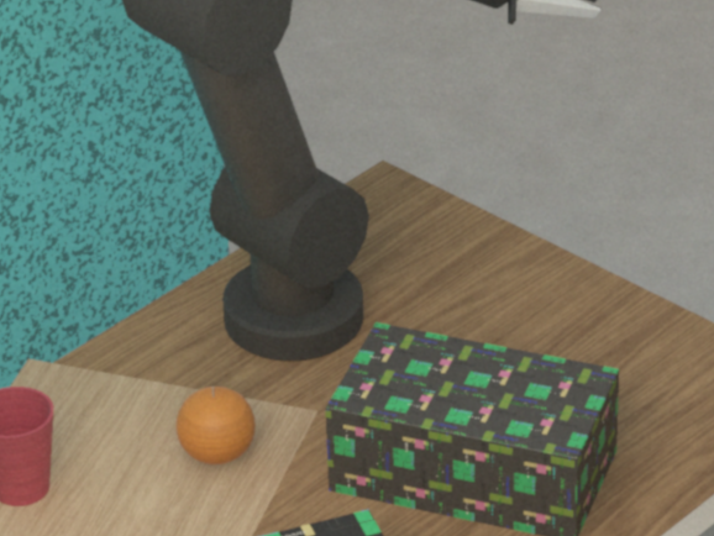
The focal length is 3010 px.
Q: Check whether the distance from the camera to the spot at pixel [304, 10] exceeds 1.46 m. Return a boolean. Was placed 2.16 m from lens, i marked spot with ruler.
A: True
